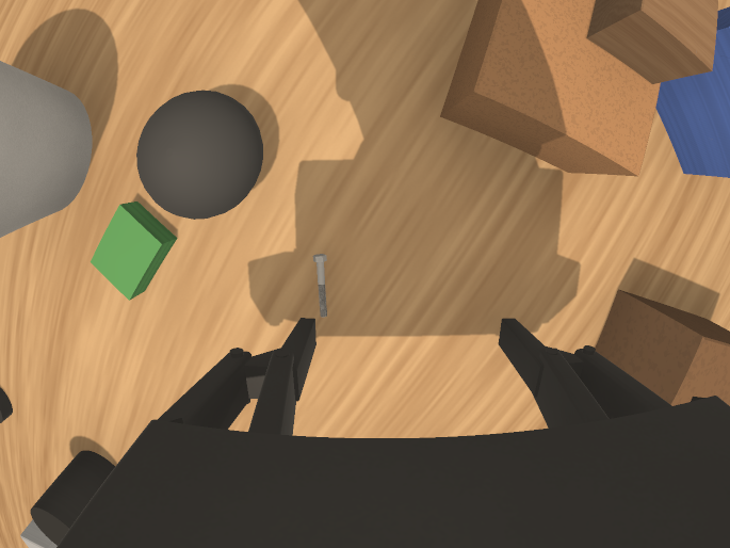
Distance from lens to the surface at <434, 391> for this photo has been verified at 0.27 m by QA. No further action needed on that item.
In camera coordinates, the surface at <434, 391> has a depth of 0.27 m.
